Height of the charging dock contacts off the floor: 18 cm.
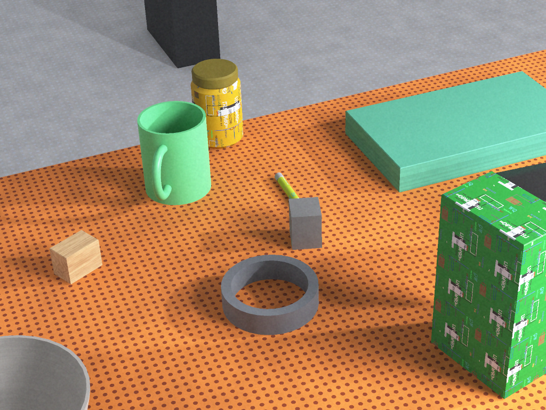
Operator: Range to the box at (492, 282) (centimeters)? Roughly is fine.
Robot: 87 cm
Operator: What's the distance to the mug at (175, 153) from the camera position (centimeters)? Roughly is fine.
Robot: 115 cm
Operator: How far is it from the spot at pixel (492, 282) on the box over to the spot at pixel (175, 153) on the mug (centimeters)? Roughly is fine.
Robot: 42 cm
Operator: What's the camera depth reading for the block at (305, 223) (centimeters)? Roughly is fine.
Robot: 109 cm
